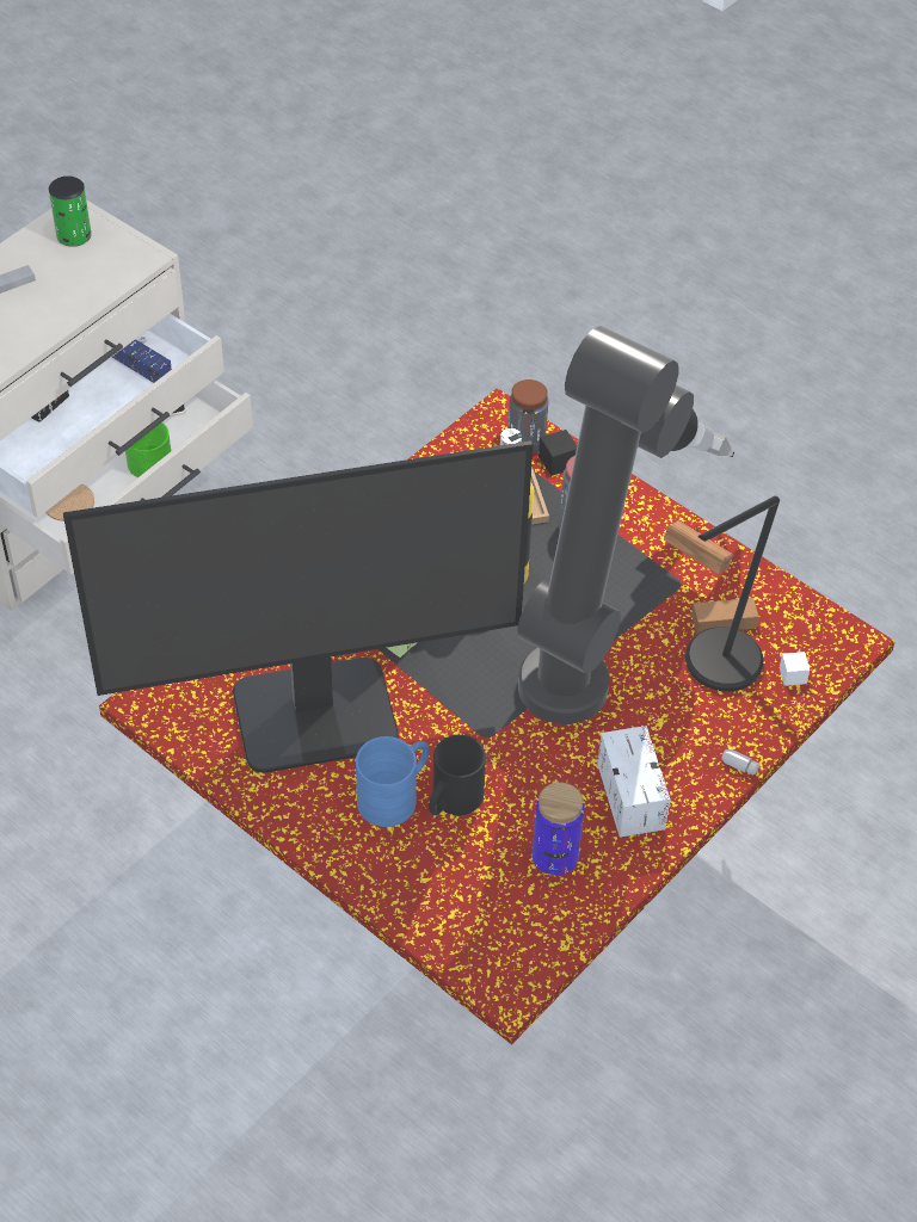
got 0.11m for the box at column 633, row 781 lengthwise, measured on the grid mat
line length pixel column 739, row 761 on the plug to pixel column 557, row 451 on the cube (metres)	0.47
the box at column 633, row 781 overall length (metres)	0.11
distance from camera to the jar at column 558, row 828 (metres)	2.08
